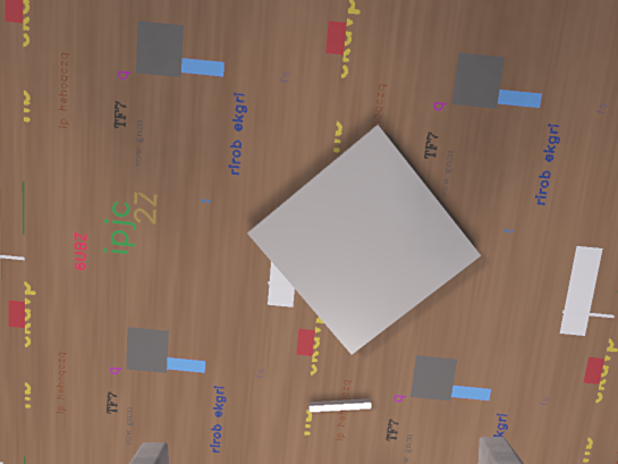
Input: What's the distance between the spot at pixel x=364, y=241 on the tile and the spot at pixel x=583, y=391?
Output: ~5.7 in.
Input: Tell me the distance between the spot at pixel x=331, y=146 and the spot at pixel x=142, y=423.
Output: ~7.1 in.
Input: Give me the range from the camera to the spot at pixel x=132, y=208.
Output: ~10 in.
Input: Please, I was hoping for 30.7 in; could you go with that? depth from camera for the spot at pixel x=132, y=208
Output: ~10 in.
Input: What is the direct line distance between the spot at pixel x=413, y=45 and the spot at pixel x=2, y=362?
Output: ~10.5 in.
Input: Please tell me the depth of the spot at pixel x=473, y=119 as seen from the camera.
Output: ~9.6 in.
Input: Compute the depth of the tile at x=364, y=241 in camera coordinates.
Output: ~9.7 in.
